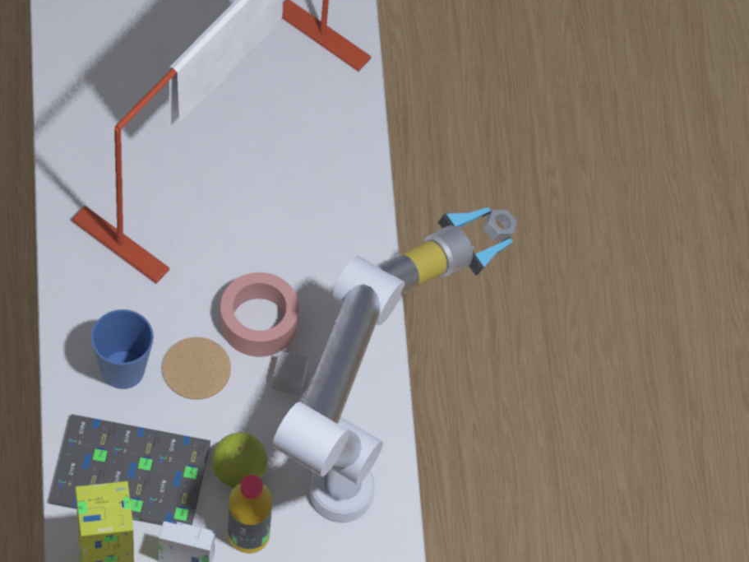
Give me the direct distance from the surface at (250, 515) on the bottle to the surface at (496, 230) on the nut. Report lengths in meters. 0.5 meters
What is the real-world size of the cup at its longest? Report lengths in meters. 0.1 meters
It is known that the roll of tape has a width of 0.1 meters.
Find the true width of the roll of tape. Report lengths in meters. 0.1 meters
